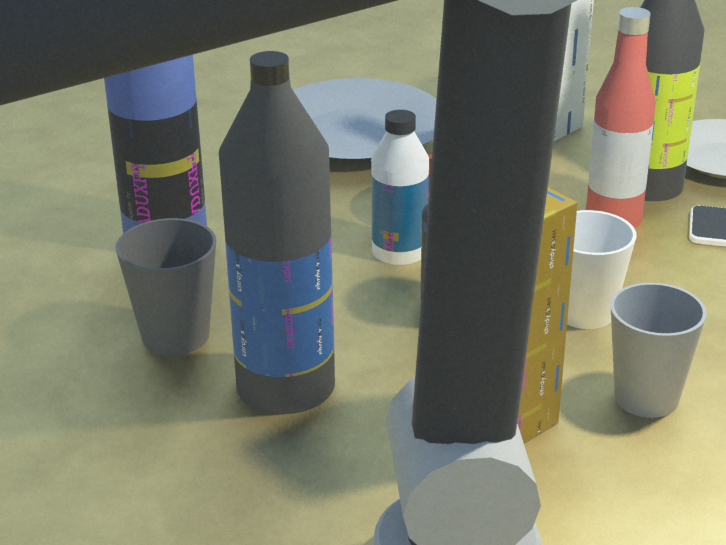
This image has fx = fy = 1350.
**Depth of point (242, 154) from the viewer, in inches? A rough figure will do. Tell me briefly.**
About 41 inches from the camera.

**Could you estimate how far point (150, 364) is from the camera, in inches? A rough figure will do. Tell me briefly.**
48 inches from the camera.

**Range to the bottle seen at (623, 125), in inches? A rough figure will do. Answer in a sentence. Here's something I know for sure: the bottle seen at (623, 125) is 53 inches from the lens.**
That's given as 53 inches.

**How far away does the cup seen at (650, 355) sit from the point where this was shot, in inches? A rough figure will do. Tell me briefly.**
Depth: 44 inches.

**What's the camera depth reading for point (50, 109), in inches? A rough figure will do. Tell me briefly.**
66 inches.

